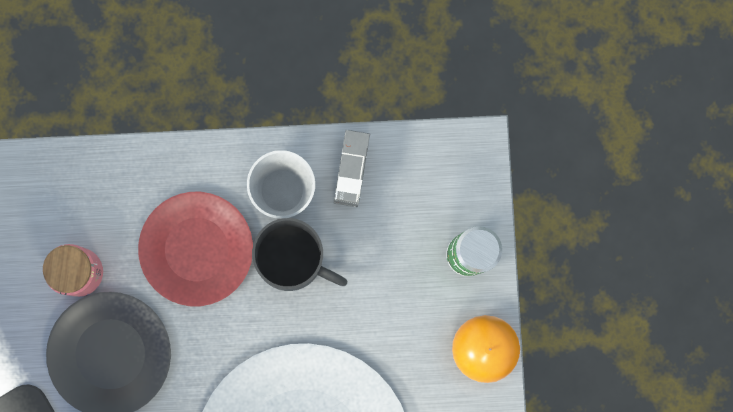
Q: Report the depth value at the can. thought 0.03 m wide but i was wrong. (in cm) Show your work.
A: Physical size ≈ 5.1 cm
Edge pixels: (464, 231), (484, 271)
Apparent size = √((484 - 464)² + (271 - 231)²) = 45 px
Focal length ≈ 1550 px
Distance = focal length · physical size / apparent size = 1550 · 5.1 / 45 = 175.7 cm
